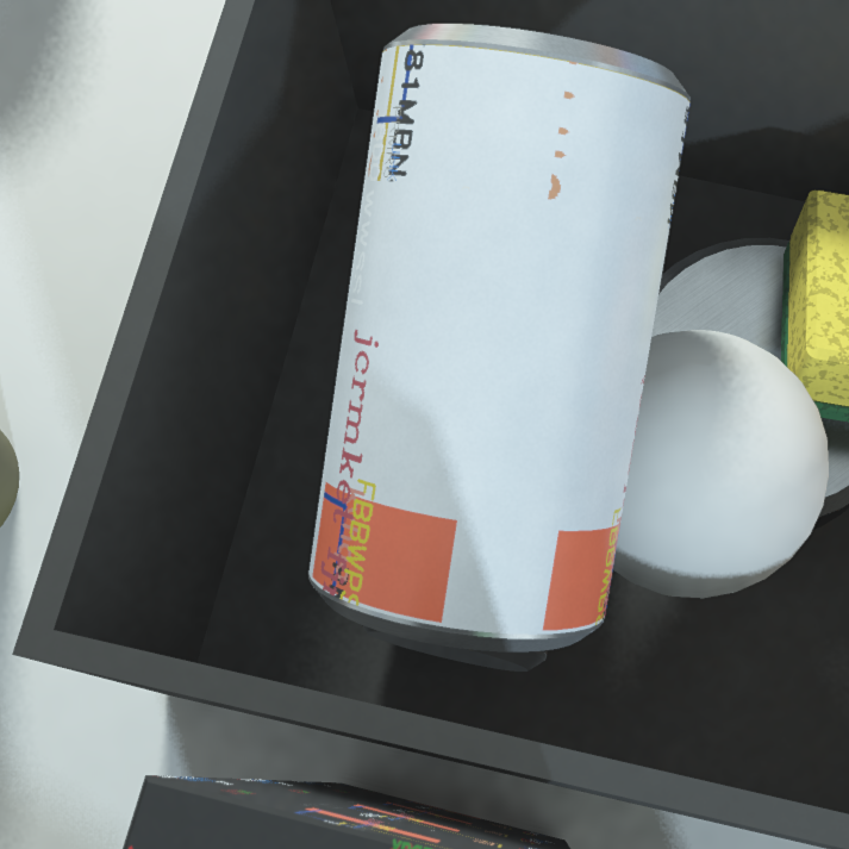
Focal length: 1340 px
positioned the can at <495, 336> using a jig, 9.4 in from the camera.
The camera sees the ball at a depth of 11 in.
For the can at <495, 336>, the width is 2.3 in.
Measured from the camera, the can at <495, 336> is 9.4 in away.
